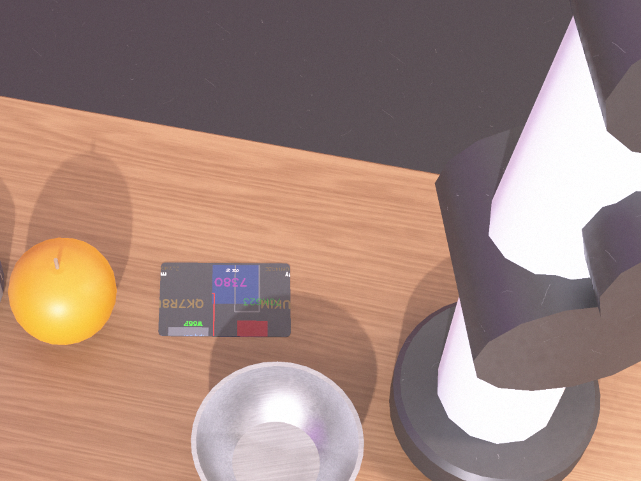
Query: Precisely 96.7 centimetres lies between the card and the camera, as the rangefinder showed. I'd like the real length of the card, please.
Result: 8.5 centimetres end to end.
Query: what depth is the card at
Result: 96.7 centimetres, going by the figure you gave.
